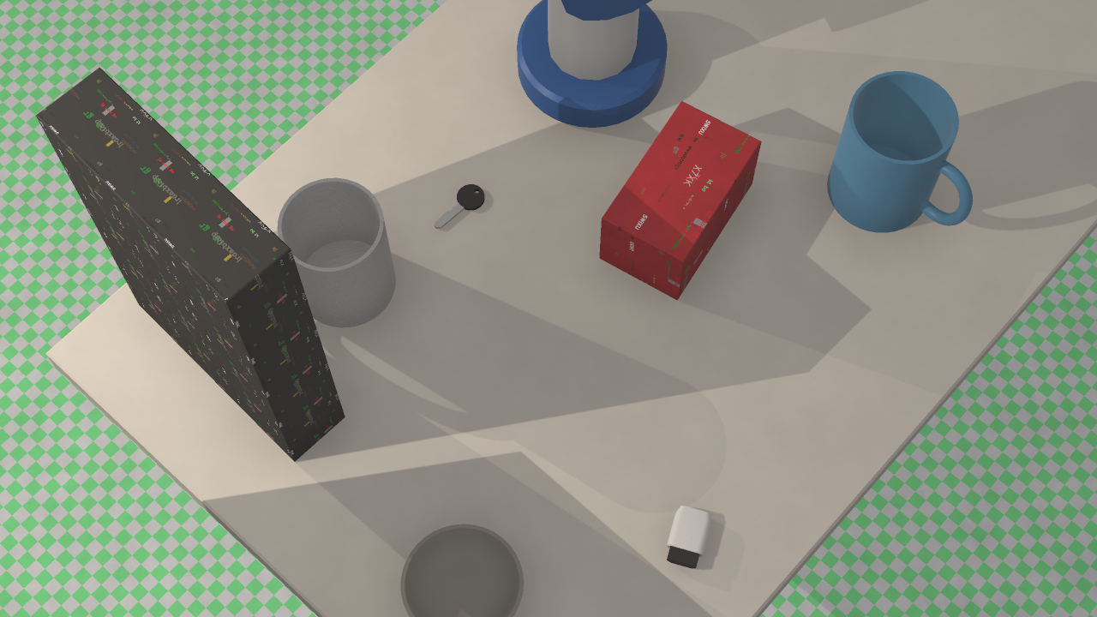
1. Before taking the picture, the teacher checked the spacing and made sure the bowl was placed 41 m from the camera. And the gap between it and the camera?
41 m can't be right. It looks like about 1.165 m.
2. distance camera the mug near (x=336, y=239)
1.28 m.
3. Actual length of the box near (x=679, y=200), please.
0.138 m.
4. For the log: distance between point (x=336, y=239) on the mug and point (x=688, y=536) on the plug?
0.366 m.
